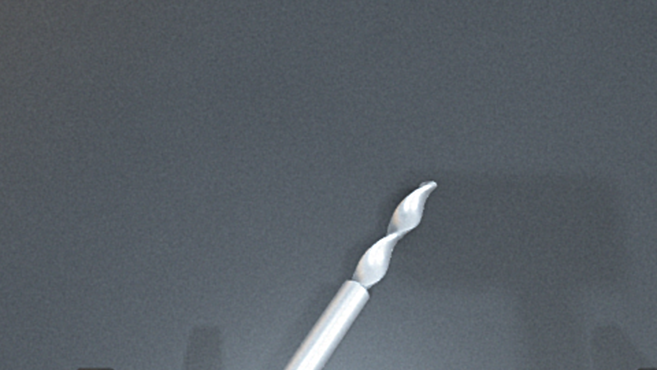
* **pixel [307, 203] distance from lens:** 19 cm.
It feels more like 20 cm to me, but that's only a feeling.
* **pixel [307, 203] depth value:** 19 cm.
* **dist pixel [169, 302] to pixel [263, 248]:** 3 cm.
